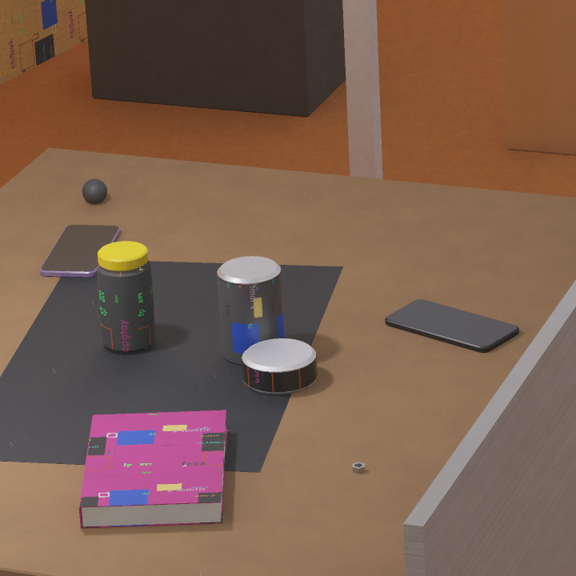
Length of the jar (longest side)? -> 0.4 ft
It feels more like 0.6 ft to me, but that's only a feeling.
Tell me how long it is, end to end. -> 0.4 ft
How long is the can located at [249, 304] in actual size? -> 0.3 ft
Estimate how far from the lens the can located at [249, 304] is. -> 11.5 ft
